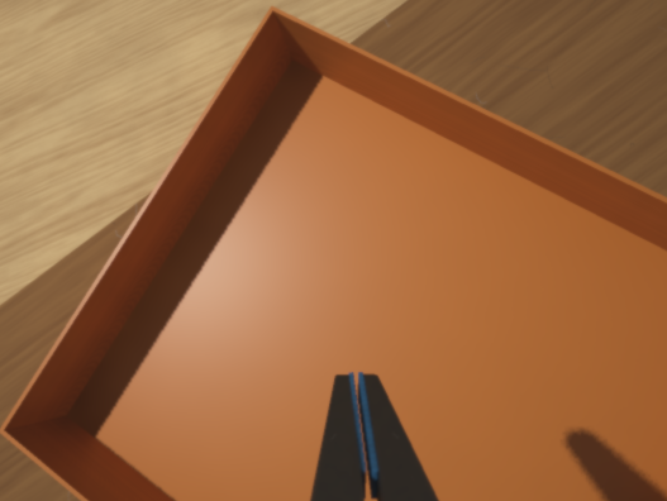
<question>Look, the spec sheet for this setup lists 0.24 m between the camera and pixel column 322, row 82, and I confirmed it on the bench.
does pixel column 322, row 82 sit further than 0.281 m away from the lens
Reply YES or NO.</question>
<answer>NO</answer>
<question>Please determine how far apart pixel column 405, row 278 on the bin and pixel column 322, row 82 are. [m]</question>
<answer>0.097</answer>
